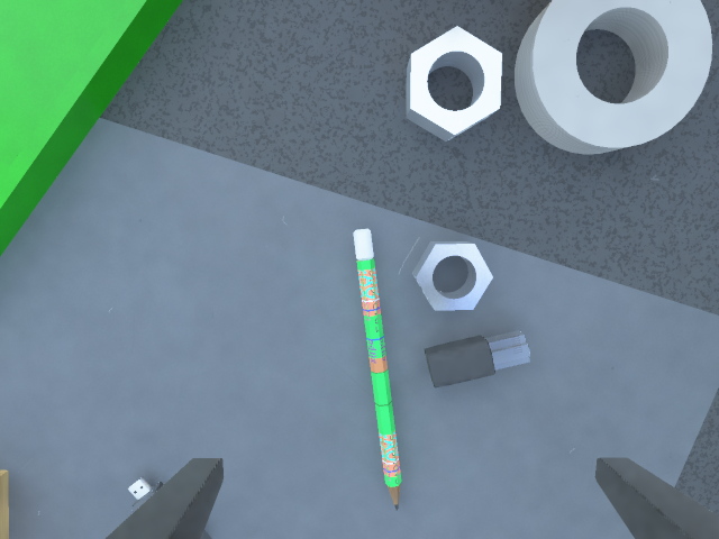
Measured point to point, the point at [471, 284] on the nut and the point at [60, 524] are 21 cm apart.
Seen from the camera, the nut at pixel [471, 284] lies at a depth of 17.7 cm.
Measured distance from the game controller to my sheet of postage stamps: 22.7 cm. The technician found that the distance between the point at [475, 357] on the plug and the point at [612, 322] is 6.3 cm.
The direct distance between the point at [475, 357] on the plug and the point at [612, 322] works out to 6.3 cm.
